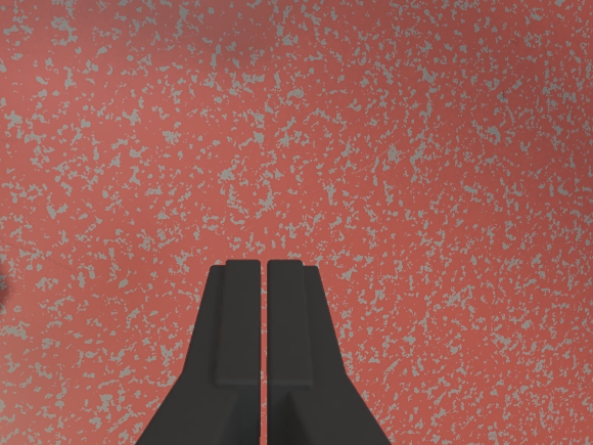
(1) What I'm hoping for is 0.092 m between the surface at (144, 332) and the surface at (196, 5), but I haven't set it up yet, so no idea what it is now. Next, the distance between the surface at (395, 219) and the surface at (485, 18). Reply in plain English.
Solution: Somewhere around 0.087 m.
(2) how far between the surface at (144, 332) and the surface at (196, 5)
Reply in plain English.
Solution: It comes to 0.112 m.
